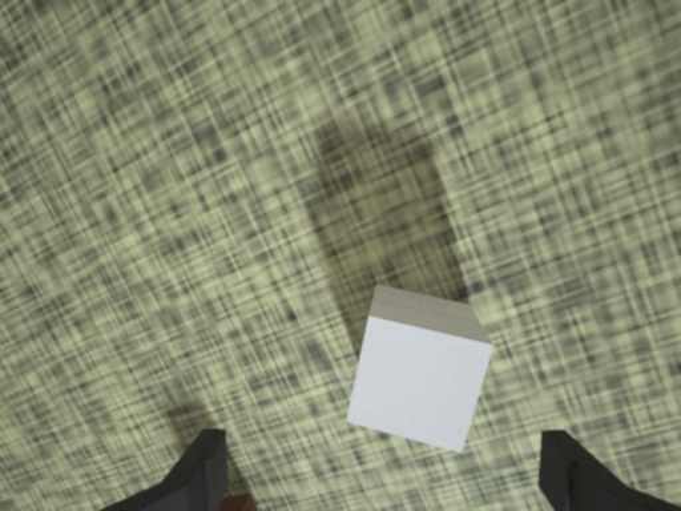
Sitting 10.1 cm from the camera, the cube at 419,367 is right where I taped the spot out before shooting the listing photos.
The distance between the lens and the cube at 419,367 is 10.1 cm.
